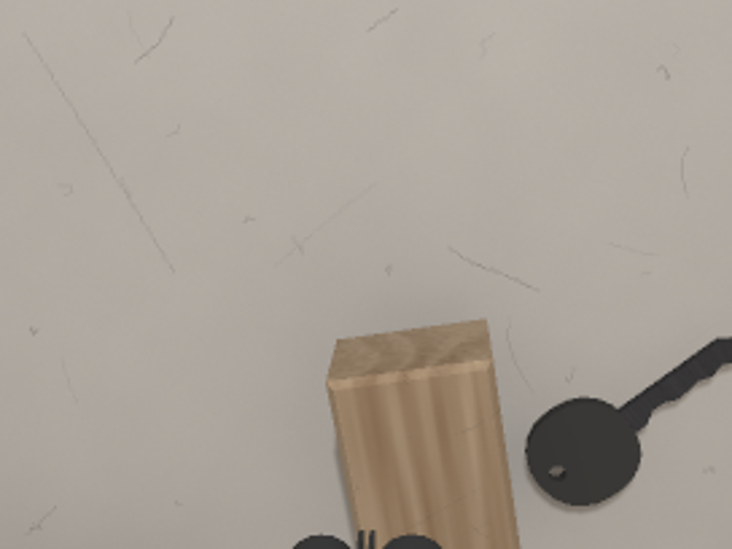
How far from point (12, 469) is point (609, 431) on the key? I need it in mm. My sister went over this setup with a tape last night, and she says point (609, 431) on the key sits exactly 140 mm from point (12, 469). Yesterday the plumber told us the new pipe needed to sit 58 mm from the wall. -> 140 mm
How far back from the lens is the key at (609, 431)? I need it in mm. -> approx. 209 mm
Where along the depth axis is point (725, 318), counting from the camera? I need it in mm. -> approx. 203 mm
